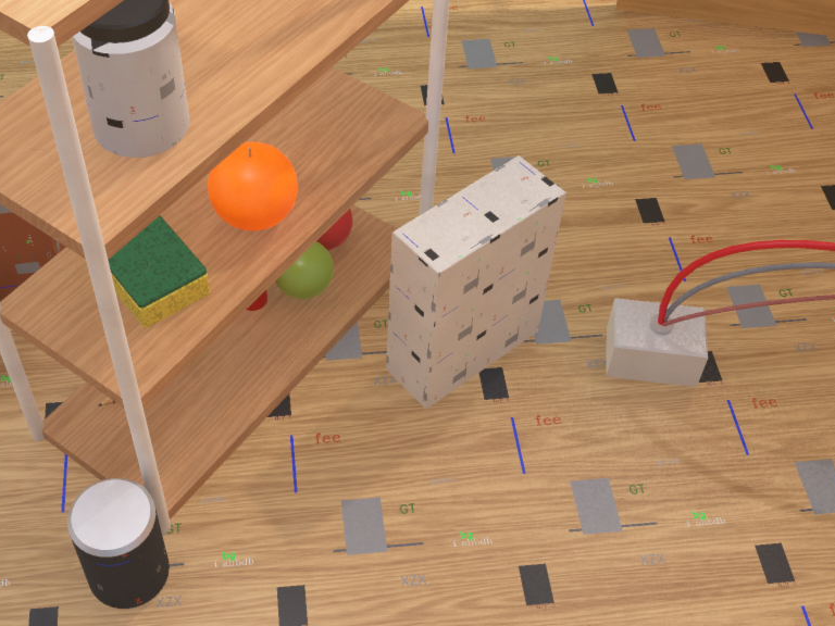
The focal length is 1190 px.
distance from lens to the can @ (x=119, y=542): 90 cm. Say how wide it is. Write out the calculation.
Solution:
Distance ≈ 90.0 cm (your figure)
Edges: (77, 554), (160, 533)
Size in the image = √((160 - 77)² + (554 - 533)²) = 86 px
True size = distance × size in the image / focal length = 90.0 × 86 / 1190 = 6.5 cm
